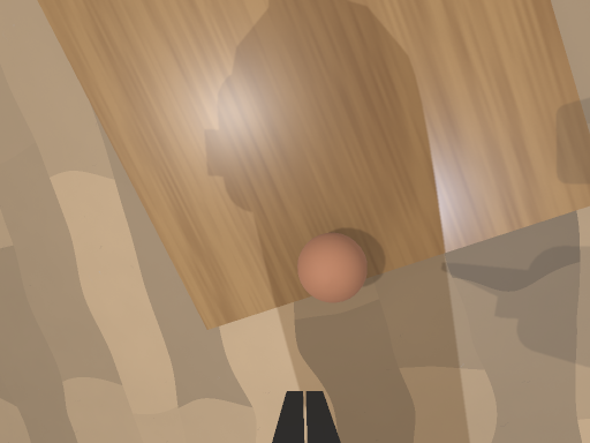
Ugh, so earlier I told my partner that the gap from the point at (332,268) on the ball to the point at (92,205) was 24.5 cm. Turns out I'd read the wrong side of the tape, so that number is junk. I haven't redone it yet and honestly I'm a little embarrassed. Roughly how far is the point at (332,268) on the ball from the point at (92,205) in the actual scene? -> roughly 18 cm
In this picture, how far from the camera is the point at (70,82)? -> It's roughly 23.4 cm from the lens.
